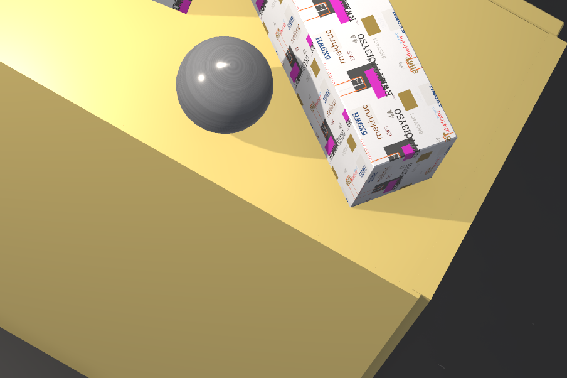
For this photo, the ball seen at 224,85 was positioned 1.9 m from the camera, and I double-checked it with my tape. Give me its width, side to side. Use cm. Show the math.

Distance = 190.0 cm (as stated)
Opposite edges: (179, 69), (270, 100)
Size in pixels = √((270 - 179)² + (100 - 69)²) = 96 px
Focal length ≈ 2450 px
Real size = distance × size in pixels / focal length = 190.0 × 96 / 2450 = 7.4 cm
